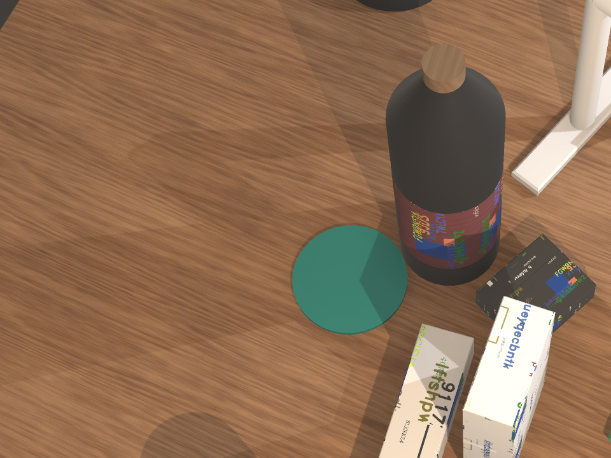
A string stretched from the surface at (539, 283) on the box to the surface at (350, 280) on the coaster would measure 165 millimetres.
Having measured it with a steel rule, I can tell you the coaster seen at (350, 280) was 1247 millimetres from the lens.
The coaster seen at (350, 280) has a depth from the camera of 1247 millimetres.
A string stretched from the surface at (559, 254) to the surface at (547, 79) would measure 187 millimetres.
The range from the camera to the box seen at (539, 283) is 1199 millimetres.
